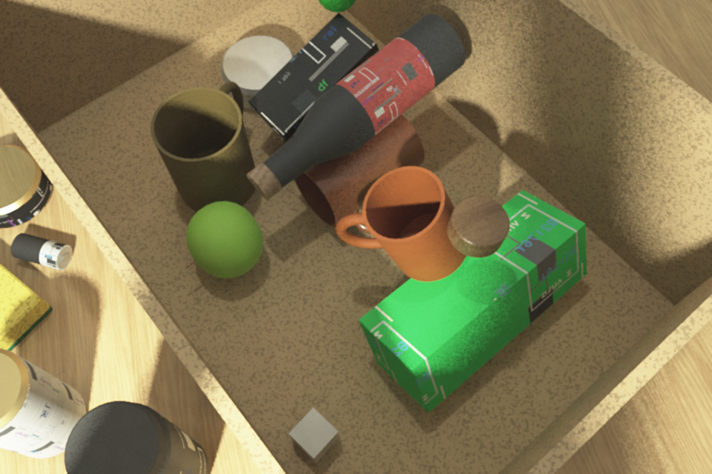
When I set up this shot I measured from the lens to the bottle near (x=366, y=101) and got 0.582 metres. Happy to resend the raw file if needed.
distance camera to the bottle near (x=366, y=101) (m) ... 0.582
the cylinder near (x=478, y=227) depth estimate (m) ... 0.494
